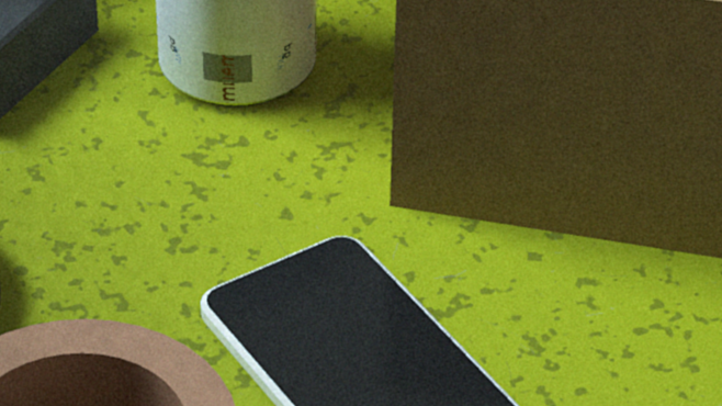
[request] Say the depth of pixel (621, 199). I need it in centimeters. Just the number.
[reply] 93.9
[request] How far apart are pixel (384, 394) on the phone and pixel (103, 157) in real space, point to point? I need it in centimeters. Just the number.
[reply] 17.8
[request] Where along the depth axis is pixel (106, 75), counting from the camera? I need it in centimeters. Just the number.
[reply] 102.7
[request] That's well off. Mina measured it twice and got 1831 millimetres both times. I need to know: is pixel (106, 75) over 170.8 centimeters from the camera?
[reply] Yes.
